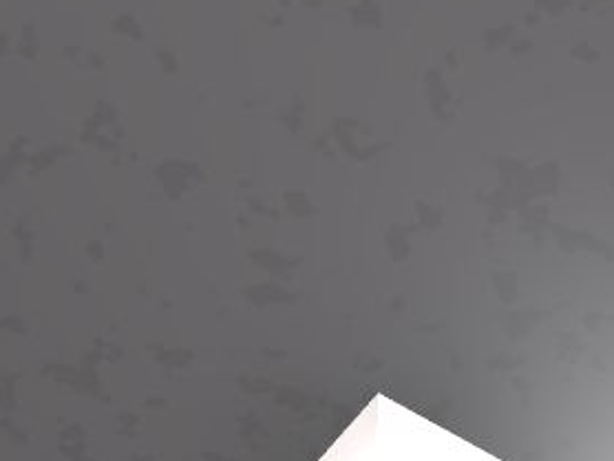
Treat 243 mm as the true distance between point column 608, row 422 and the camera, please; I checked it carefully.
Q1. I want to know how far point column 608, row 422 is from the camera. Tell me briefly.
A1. Point column 608, row 422 has a depth from the camera of 243 mm.

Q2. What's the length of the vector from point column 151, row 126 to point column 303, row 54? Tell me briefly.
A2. The distance from point column 151, row 126 to point column 303, row 54 is 39 mm.

